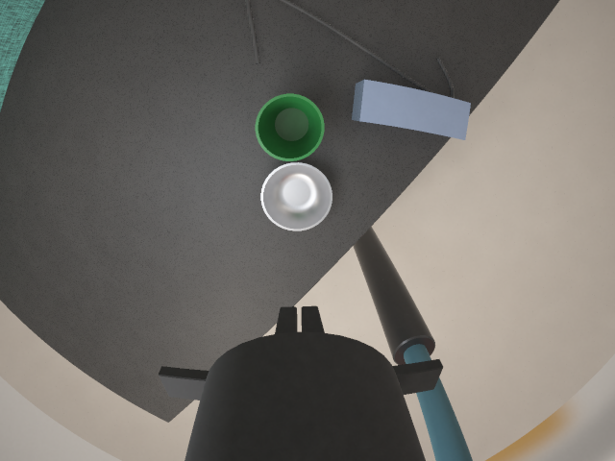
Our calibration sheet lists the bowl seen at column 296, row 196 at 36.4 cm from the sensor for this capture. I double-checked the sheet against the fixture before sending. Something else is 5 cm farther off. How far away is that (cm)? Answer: That would be 41.4 cm.
